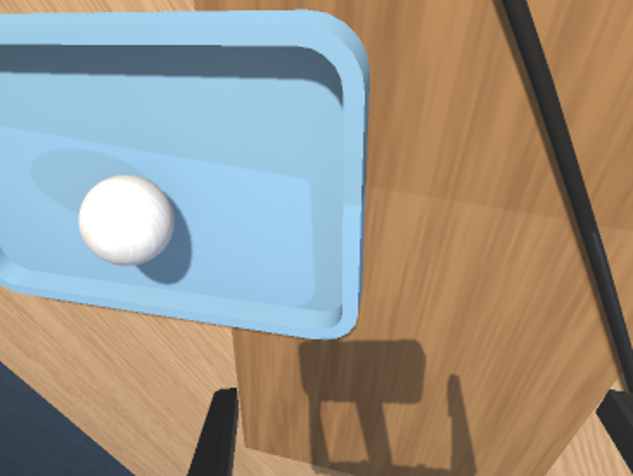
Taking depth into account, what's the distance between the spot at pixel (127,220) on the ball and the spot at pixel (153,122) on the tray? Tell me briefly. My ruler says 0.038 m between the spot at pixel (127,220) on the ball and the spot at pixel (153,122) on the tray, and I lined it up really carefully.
According to the information above, 0.038 m.

